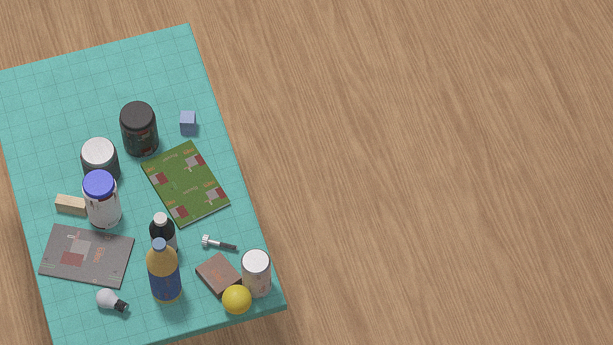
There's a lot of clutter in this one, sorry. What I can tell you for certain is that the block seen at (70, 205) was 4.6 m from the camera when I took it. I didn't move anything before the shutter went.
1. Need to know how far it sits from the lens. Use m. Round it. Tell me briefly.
4.6 m, going by the figure you gave.
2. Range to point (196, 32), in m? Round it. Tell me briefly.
Depth: 6 m.
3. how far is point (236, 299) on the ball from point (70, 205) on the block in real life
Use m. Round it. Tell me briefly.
I get 0.6 m.
